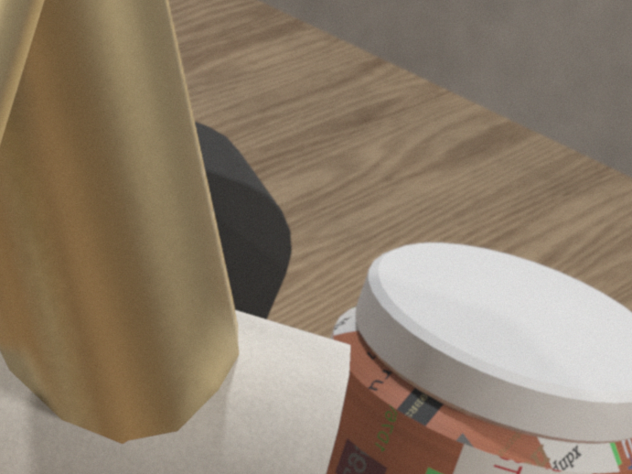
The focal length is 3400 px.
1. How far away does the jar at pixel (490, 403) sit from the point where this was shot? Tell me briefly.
Approximately 830mm.
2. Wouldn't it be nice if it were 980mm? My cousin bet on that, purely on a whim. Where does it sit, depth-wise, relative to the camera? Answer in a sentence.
It's roughly 830mm from the lens.
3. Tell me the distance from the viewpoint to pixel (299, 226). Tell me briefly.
Looks like 1190mm.
